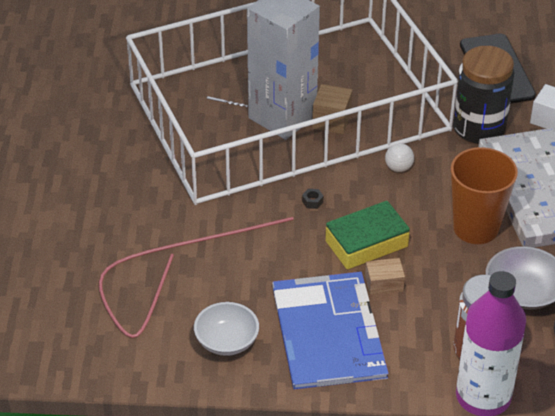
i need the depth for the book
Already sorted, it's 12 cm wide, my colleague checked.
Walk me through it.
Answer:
Physical size ≈ 12.0 cm (your figure)
Edges: (283, 339), (374, 320)
Size in pixels = √((374 - 283)² + (339 - 320)²) = 93 px
Focal length ≈ 1500 px
Distance from the camera = focal length × physical size / size in pixels = 1500 × 12.0 / 93 = 193.5 cm
